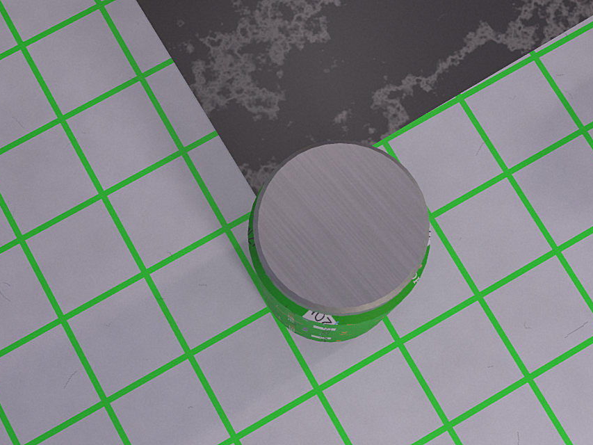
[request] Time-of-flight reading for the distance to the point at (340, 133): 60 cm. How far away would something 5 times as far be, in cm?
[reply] 300 cm
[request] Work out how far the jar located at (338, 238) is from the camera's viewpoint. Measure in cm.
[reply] ~41.8 cm
